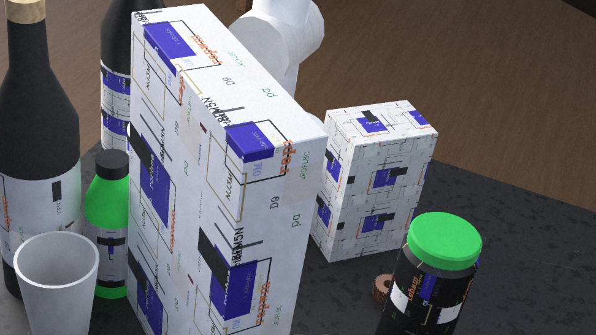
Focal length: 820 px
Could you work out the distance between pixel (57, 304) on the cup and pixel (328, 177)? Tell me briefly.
roughly 30 cm
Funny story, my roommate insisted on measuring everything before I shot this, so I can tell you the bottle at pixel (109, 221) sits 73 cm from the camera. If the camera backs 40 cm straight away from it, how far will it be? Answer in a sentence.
That would be 113 cm.
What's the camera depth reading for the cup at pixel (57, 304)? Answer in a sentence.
That's 68 cm.
